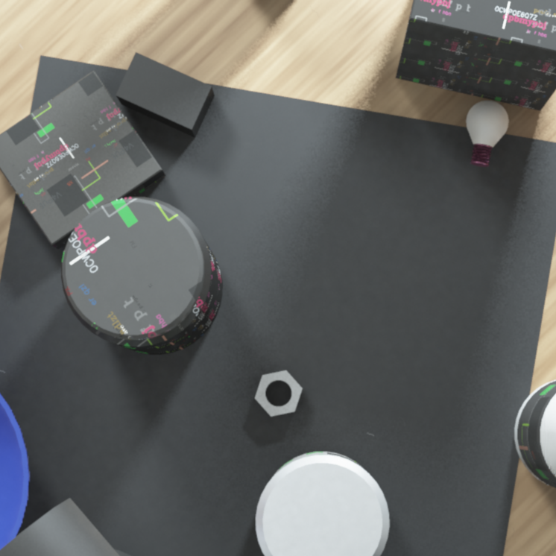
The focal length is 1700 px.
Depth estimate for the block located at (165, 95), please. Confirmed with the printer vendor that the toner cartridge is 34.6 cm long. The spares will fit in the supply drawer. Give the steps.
True size ≈ 5.4 cm
Opposite edges: (124, 76), (205, 113)
Size in pixels = √((205 − 124)² + (113 − 76)²) = 89 px
Depth = focal length × true size / size in pixels = 1700 × 5.4 / 89 = 103.1 cm
